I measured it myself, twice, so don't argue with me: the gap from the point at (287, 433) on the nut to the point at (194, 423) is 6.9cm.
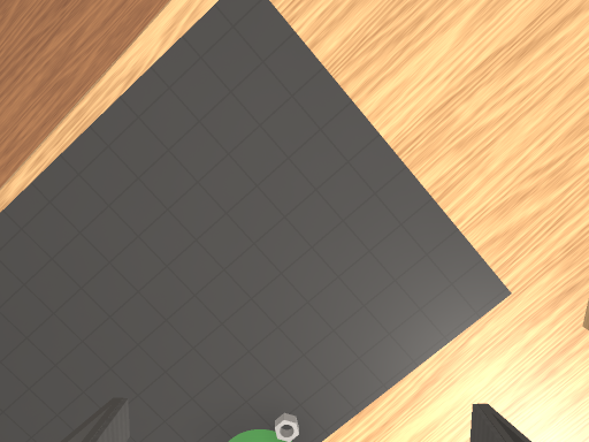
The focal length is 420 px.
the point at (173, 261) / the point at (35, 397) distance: 14.9cm
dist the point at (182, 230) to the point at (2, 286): 13.4cm
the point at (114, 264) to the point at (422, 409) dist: 24.7cm
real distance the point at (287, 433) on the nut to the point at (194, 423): 6.9cm
